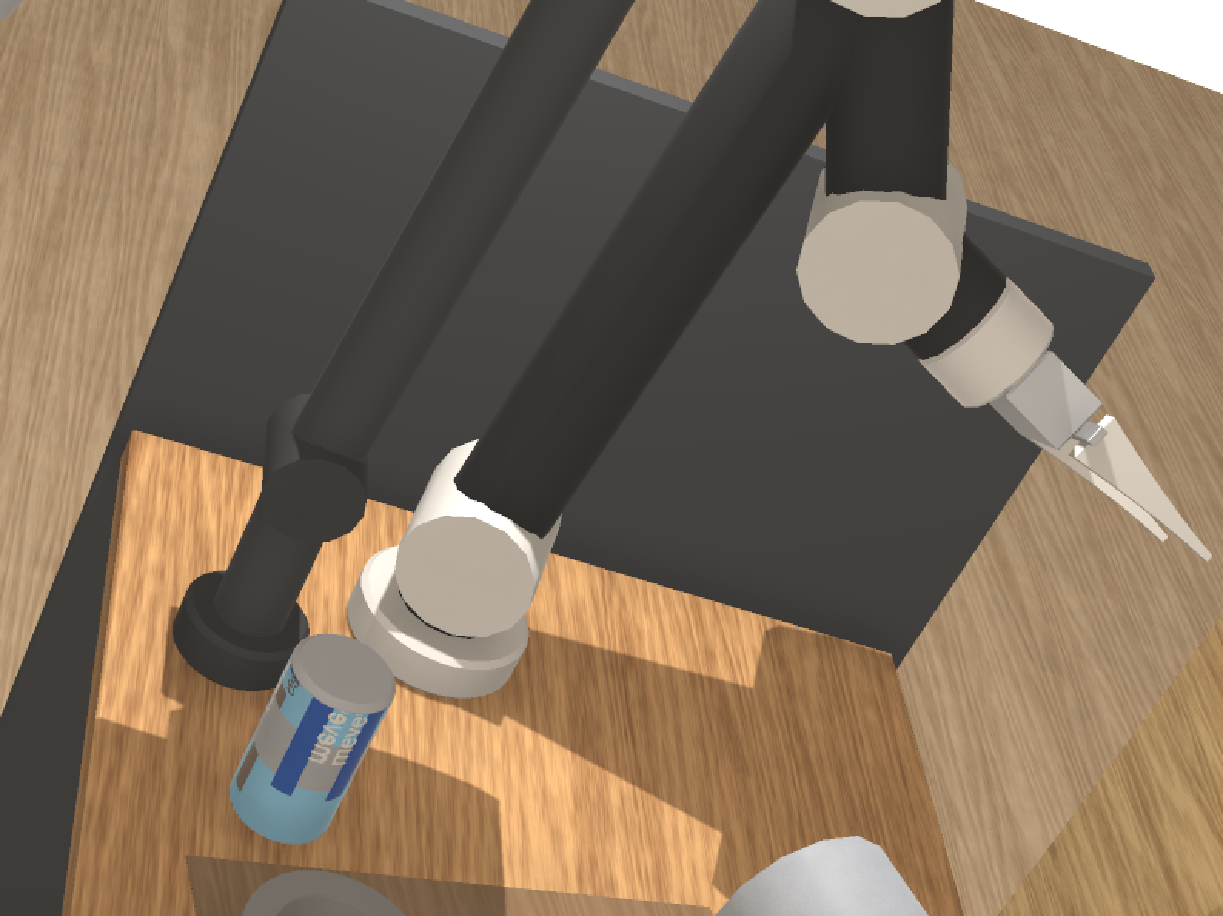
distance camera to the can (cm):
142
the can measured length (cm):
13
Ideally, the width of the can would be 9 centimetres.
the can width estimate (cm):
6
